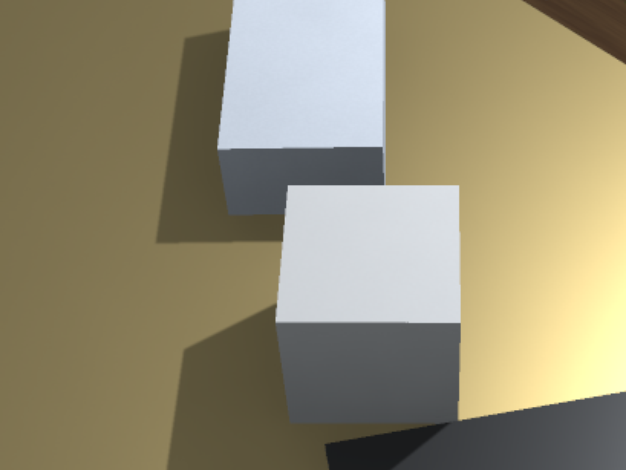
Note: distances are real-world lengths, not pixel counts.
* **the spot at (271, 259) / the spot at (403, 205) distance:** 5 centimetres
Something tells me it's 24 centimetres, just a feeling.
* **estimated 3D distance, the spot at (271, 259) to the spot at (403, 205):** 5 centimetres
